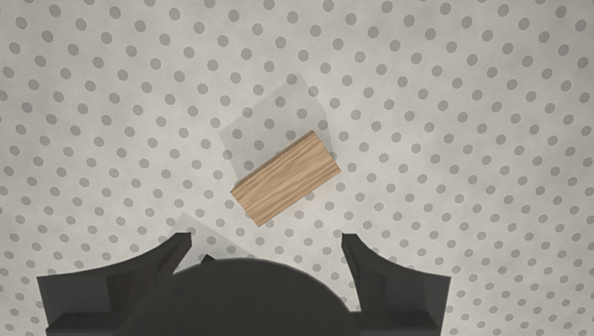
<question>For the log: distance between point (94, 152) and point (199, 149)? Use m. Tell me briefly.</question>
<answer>Around 0.098 meters.</answer>
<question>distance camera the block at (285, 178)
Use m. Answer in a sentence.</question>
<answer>Its depth is about 0.206 meters.</answer>
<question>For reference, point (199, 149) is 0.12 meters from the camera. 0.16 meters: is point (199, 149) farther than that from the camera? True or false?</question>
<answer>false</answer>
